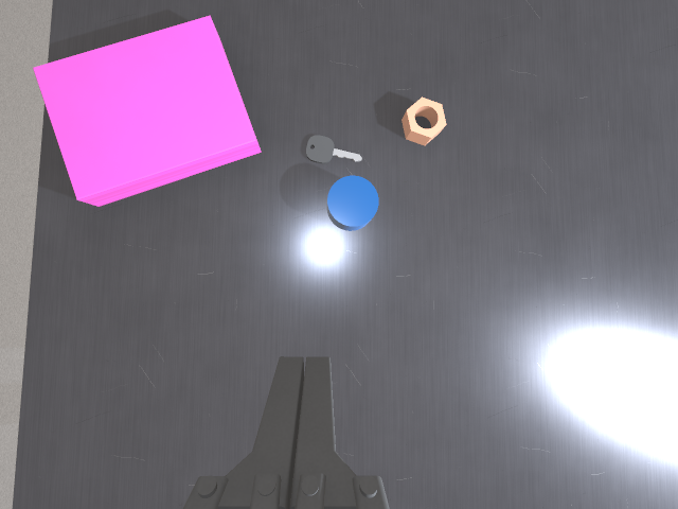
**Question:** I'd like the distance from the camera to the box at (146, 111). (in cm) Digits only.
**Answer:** 24.6

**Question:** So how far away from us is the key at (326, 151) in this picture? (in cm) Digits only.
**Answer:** 27.5

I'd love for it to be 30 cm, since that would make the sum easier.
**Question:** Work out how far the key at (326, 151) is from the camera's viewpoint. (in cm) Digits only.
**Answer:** 27.5

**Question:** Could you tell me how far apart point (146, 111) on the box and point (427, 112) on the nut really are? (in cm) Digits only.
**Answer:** 23.6

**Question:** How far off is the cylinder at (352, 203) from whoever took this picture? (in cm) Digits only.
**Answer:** 25.1

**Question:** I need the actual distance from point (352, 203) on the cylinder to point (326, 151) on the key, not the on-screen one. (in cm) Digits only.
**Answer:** 6

